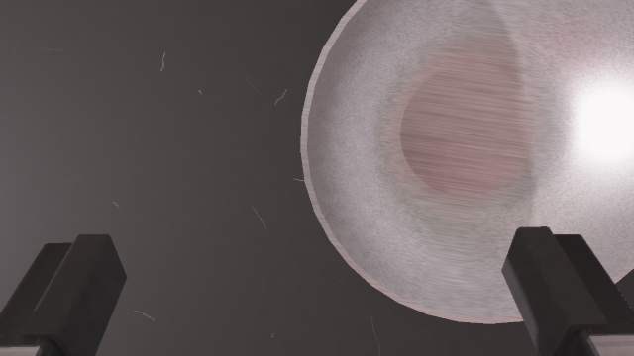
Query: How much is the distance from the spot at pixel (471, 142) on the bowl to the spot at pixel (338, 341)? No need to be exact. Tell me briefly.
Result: Close to 15 cm.
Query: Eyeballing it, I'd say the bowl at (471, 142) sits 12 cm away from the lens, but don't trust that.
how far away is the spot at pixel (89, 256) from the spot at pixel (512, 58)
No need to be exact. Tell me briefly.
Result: Around 22 cm, point to point.
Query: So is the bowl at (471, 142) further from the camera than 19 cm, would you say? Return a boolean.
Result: true
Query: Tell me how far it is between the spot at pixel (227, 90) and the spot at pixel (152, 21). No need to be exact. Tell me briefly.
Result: 6 cm
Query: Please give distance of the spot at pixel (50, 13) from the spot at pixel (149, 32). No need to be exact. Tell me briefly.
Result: The distance is about 6 cm.
